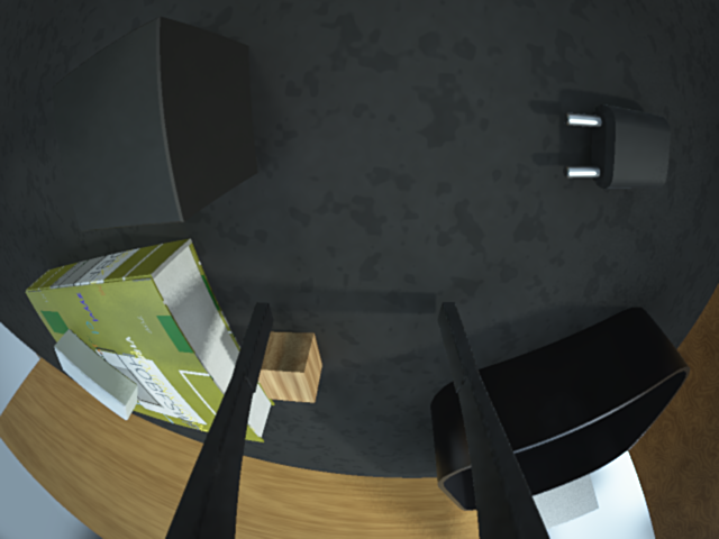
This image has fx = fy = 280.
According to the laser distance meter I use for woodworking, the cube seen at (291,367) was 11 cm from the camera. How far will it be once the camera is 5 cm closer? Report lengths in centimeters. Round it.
6 cm

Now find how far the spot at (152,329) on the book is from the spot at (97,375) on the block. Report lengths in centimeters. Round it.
8 cm

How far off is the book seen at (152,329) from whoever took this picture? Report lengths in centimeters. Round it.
10 cm

